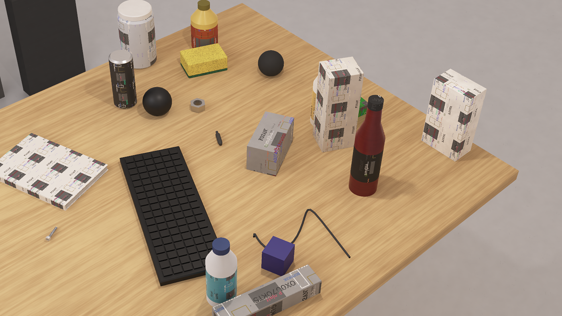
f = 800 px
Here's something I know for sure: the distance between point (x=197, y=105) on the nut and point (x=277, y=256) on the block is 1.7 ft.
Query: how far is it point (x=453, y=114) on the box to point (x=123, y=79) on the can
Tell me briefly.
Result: Straight line: 2.4 ft.
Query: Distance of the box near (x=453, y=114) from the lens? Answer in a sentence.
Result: The camera is 5.6 ft from the box near (x=453, y=114).
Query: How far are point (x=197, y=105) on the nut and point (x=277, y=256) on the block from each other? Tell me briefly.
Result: Straight line: 1.7 ft.
